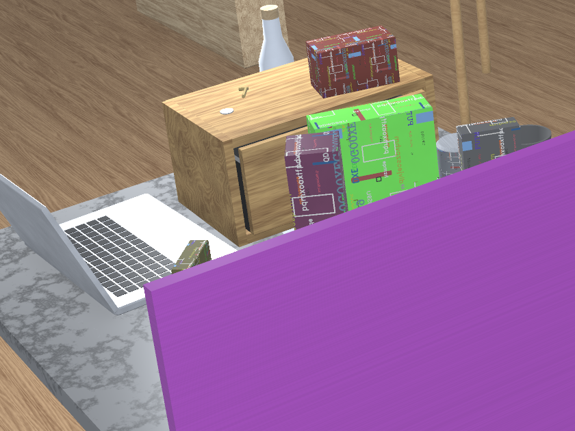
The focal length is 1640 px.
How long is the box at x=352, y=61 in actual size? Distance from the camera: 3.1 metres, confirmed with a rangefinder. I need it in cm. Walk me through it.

Depth = 310.0 cm, as given
Edges: (309, 70), (396, 52)
Apparent size = sqrt((396 - 309)**2 + (70 - 52)**2) = 89 px
Real size = depth * apparent size / focal length = 310.0 * 89 / 1640 = 16.8 cm
